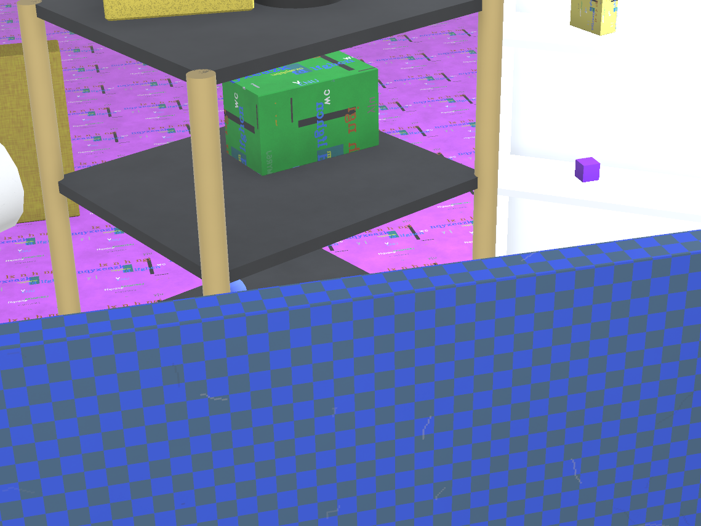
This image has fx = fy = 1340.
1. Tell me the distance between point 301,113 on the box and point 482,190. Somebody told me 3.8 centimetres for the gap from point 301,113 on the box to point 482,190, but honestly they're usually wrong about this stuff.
About 16.7 centimetres.
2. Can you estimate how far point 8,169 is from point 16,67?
About 252.5 centimetres.
